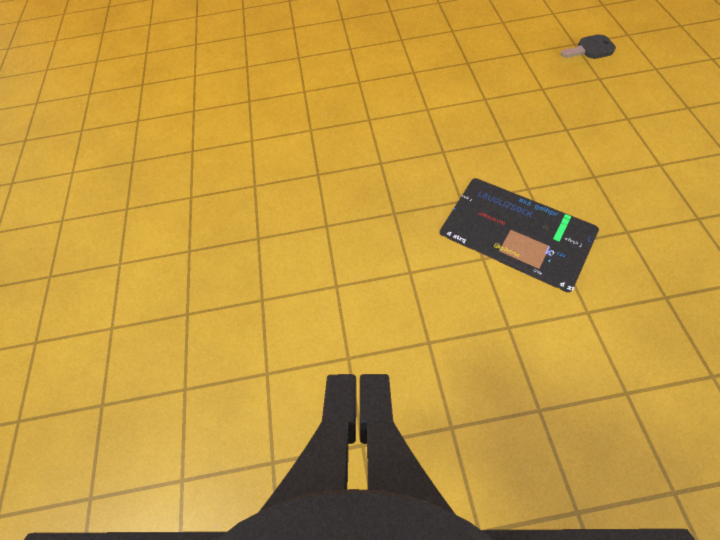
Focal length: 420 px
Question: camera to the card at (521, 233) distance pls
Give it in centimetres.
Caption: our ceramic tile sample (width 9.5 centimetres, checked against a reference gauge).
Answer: about 26.9 centimetres

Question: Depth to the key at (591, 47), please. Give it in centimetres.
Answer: about 34.7 centimetres

